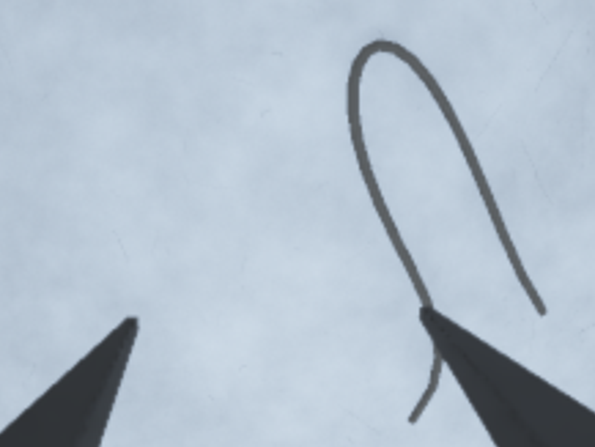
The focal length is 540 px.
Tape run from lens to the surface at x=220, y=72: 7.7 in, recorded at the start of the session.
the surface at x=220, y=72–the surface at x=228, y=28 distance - 0.7 in.
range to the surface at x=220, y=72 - 7.7 in.
